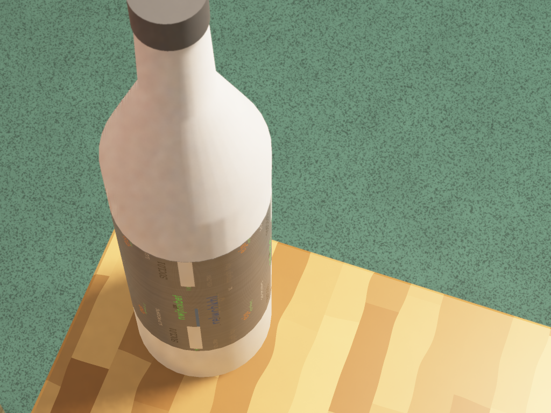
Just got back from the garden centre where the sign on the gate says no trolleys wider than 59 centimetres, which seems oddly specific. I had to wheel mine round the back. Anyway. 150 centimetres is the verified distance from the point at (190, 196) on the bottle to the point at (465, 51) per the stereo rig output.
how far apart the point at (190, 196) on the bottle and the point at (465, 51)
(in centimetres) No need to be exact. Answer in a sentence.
I get 150 centimetres.

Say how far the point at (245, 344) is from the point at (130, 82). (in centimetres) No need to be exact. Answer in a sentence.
It comes to 125 centimetres.

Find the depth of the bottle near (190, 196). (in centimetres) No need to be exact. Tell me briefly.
73 centimetres.

